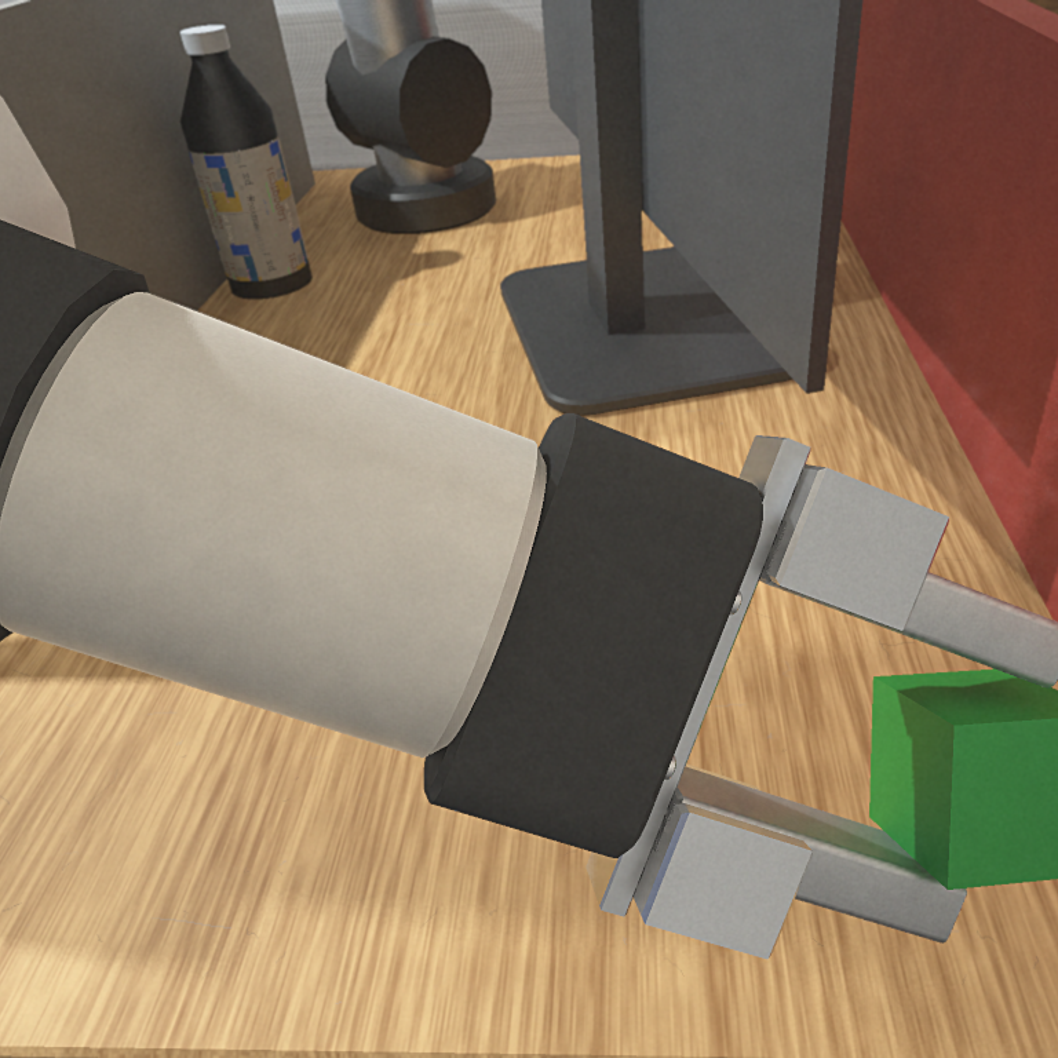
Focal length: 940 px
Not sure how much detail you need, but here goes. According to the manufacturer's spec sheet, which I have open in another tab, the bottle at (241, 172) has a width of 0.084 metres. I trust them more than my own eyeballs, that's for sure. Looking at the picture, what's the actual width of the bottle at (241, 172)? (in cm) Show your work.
Real size ≈ 8.4 cm (given)
So the width is 8.4 cm.
